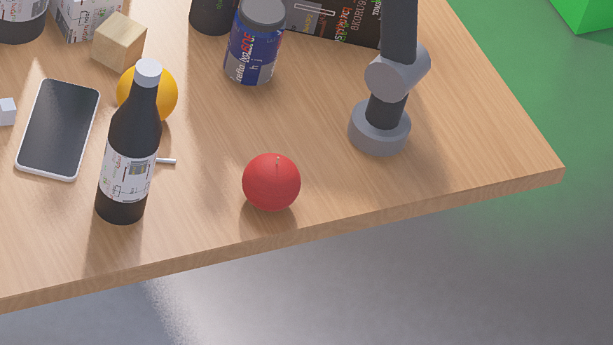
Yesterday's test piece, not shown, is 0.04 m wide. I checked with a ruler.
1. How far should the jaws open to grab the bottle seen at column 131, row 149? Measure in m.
roughly 0.06 m
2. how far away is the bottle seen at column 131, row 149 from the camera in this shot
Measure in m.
roughly 2.45 m
